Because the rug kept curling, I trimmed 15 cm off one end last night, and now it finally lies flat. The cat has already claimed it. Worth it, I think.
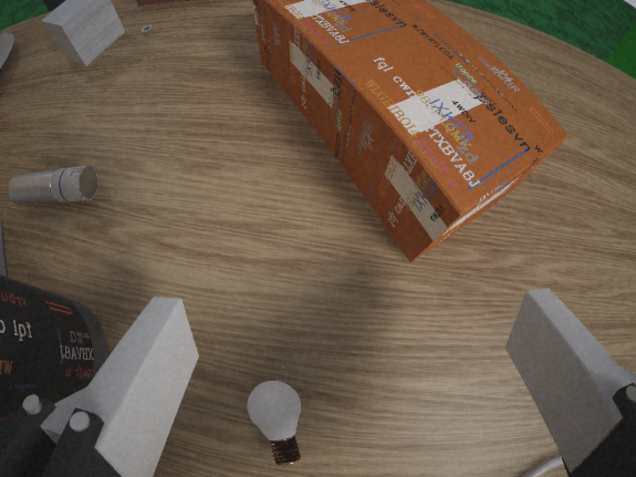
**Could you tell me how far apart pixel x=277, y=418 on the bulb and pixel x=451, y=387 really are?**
It comes to 8.5 cm.

